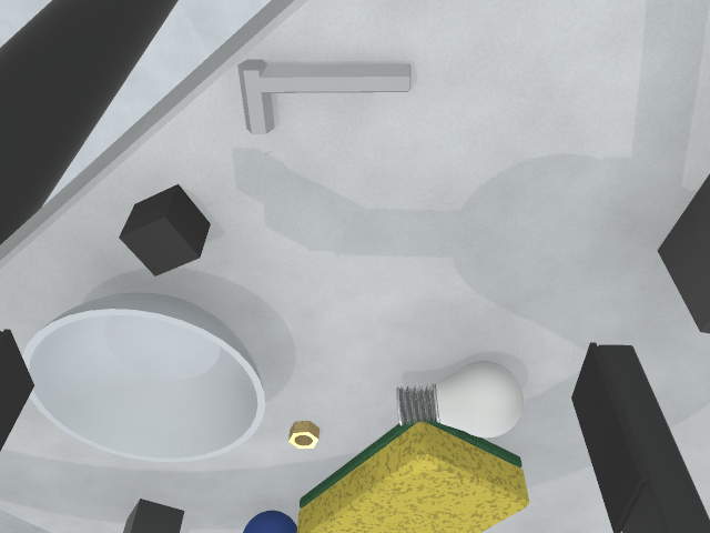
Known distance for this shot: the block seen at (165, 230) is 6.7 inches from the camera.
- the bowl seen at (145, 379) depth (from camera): 9 inches
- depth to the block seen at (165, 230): 6.7 inches
